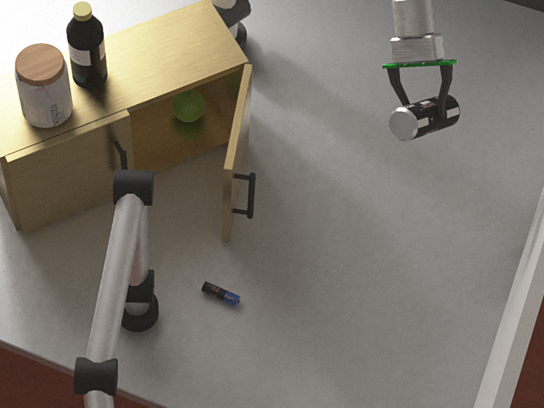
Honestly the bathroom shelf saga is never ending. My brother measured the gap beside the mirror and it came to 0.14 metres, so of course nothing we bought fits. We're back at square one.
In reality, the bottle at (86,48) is 0.06 metres wide.
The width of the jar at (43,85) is 0.08 metres.
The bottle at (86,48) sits 2 metres from the camera.
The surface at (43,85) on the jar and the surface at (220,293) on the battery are 0.47 metres apart.
